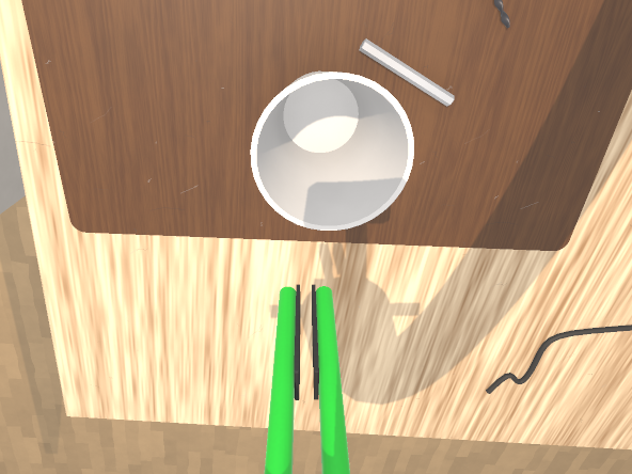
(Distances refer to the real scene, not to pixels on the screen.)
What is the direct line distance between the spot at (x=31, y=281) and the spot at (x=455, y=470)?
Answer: approx. 176.7 cm
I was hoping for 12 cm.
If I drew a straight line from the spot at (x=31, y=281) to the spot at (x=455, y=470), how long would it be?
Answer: approx. 176.7 cm
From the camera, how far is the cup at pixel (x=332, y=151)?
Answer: approx. 30.7 cm
